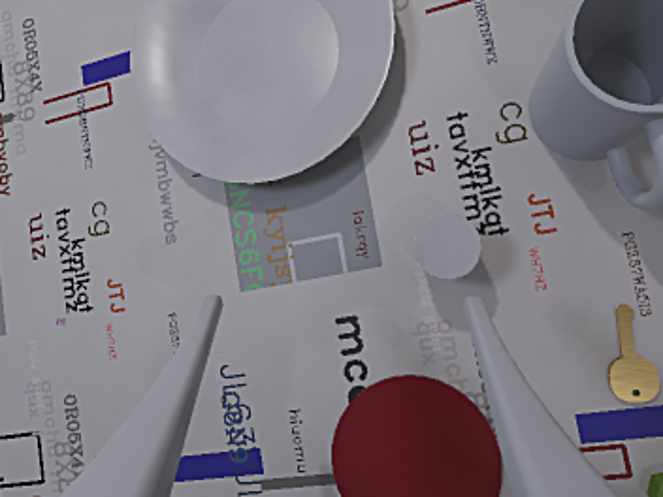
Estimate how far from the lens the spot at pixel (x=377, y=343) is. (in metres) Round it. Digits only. 0.26
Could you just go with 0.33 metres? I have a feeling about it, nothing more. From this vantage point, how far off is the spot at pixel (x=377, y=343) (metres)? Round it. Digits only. 0.26
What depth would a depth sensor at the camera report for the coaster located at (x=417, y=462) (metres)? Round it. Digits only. 0.25
